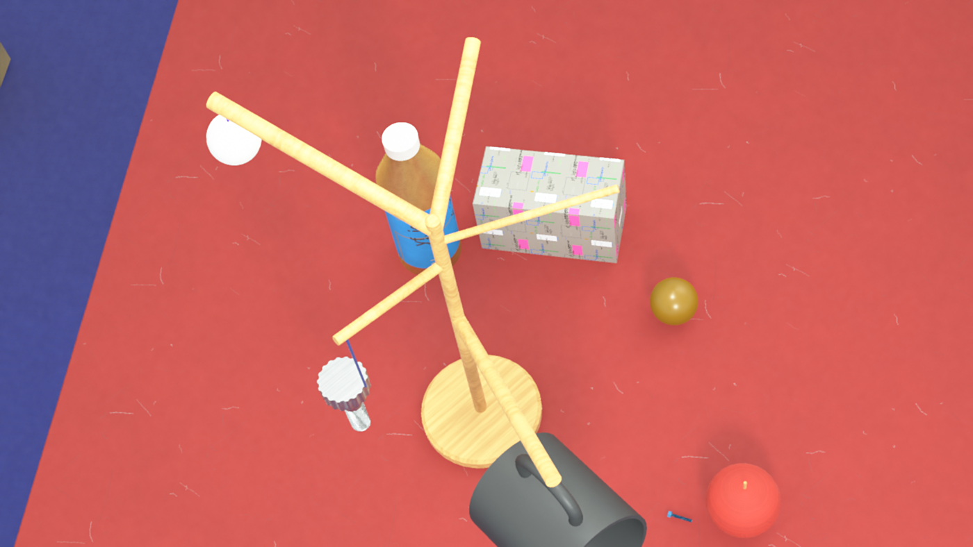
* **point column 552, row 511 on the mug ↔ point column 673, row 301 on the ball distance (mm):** 314
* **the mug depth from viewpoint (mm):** 1035
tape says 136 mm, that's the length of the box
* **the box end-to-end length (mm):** 136
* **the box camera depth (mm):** 1320
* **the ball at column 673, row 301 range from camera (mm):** 1290
